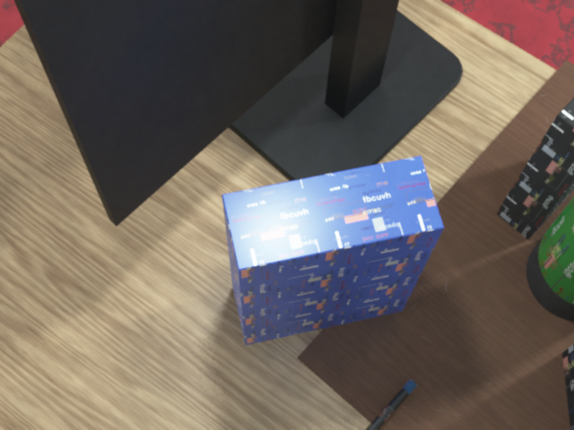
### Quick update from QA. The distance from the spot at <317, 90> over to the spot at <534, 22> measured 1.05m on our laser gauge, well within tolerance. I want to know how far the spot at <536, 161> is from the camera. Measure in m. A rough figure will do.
0.71m

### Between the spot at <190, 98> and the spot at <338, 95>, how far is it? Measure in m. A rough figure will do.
0.23m

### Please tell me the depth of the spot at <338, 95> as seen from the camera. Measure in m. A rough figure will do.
0.82m

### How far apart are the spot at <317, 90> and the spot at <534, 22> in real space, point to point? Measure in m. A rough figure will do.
1.05m

